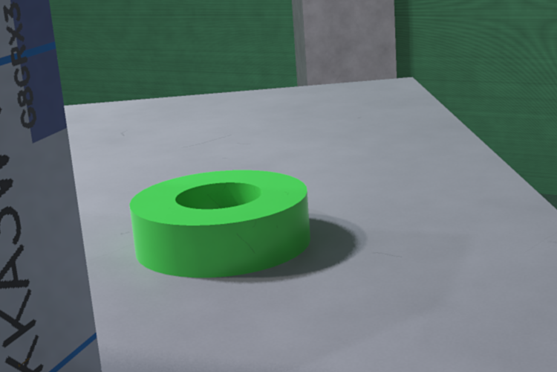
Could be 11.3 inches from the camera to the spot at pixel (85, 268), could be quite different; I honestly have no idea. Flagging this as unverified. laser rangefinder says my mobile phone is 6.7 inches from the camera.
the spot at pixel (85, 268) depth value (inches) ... 9.8
